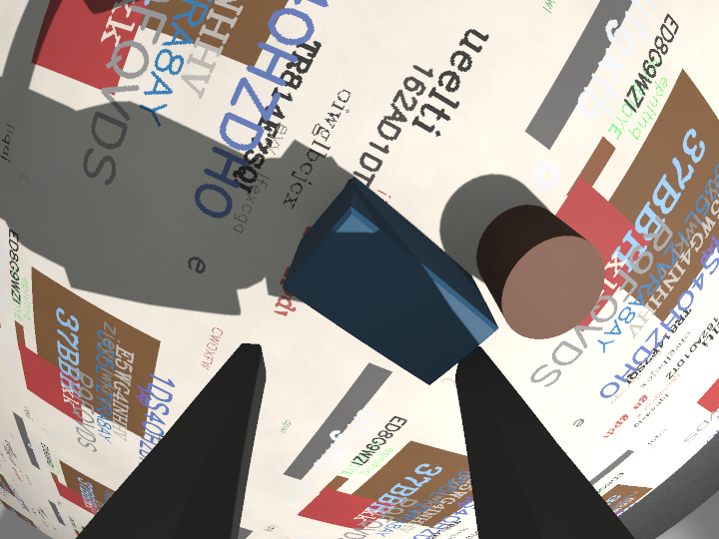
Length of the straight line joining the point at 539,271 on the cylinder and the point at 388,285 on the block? 46 millimeters.
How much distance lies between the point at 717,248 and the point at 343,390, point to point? 206 millimeters.
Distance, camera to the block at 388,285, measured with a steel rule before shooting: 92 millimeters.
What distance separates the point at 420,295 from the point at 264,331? 73 millimeters.
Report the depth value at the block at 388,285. 92 millimeters.
